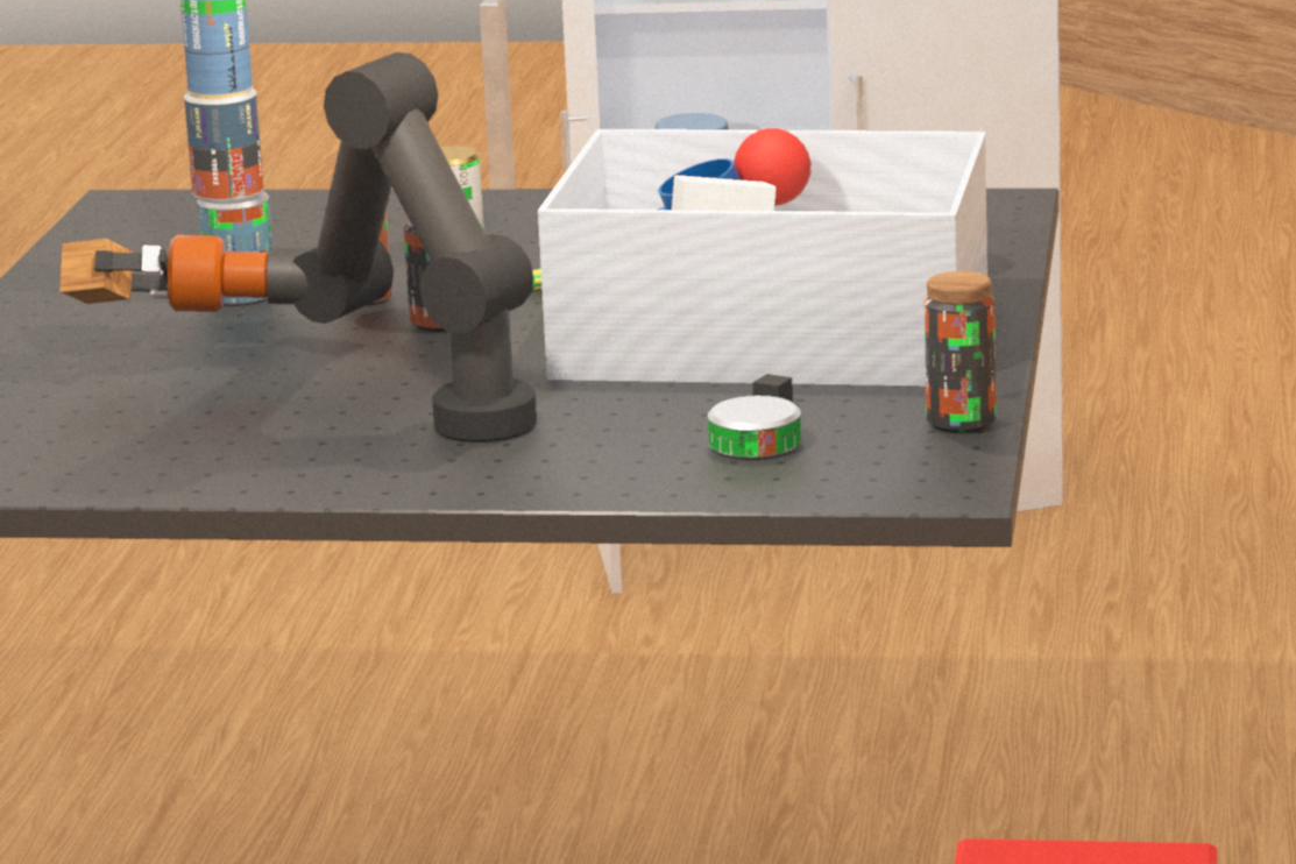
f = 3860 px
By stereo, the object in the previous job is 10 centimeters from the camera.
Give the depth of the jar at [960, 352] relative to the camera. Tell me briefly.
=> 352 centimeters from the camera.
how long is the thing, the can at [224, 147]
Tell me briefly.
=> 11 centimeters.
